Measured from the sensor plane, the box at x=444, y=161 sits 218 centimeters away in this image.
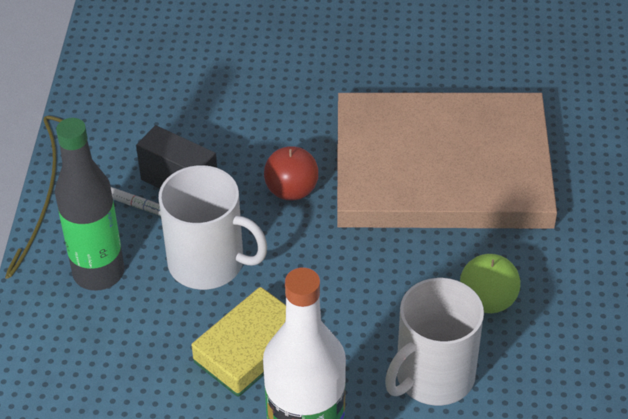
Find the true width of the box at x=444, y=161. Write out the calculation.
Depth ~ 218.0 cm (from the question)
Opposite edges: (338, 160), (550, 160)
Apparent size = 550 - 338 = 212 px
Focal length ~ 1450 px
True size = depth * apparent size / focal length = 218.0 * 212 / 1450 = 31.9 cm
